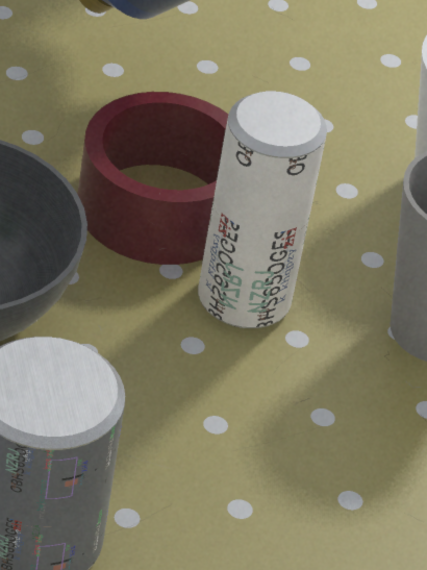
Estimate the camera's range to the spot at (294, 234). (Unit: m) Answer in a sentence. The z-distance from the camera to the spot at (294, 234) is 1.41 m.
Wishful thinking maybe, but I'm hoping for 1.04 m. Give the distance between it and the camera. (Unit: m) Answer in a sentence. The spot at (294, 234) has a depth from the camera of 1.41 m.
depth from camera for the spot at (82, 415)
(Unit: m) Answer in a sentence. The spot at (82, 415) sits 1.24 m from the camera.
